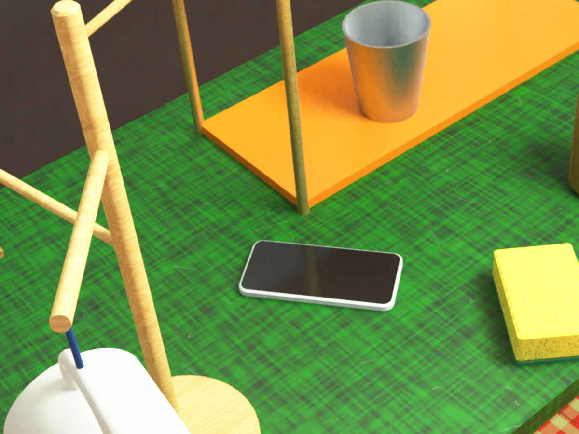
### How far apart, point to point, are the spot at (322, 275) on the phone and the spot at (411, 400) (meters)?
0.155 m

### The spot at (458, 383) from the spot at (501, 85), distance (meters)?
0.408 m

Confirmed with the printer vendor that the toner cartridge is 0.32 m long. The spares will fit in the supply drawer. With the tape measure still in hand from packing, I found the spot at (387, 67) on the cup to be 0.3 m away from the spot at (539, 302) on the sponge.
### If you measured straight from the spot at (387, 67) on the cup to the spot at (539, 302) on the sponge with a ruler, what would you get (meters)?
0.3 m

